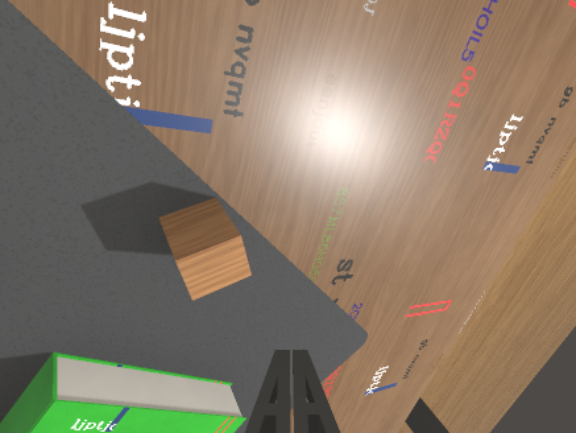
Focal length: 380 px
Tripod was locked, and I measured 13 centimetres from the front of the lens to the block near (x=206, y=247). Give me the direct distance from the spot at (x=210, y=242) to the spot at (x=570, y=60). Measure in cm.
22

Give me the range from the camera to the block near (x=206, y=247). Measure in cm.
13

